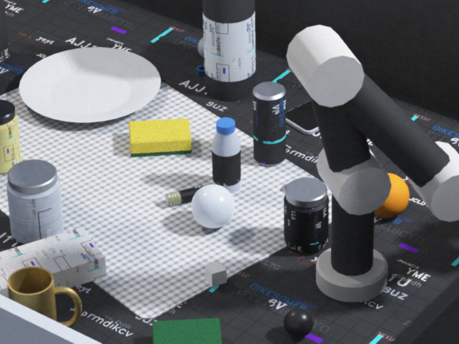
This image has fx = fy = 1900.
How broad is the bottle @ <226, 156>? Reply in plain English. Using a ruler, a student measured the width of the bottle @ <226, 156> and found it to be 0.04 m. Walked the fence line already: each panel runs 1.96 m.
0.04 m

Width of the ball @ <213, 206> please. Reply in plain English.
0.06 m

